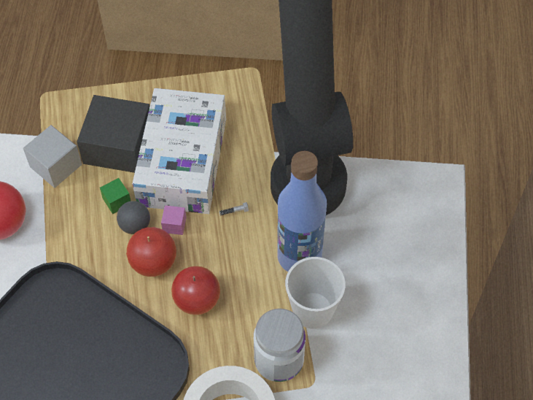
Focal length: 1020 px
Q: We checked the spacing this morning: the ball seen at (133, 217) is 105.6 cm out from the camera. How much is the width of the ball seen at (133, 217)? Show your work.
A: Depth: about 105.6 cm (given)
Edges: (118, 224), (147, 209)
Span in the image = sqrt((147 - 118)^2 + (224 - 209)^2) = 33 px
Physical span = depth * span in the image / focal length = 105.6 * 33 / 1020 = 3.4 cm
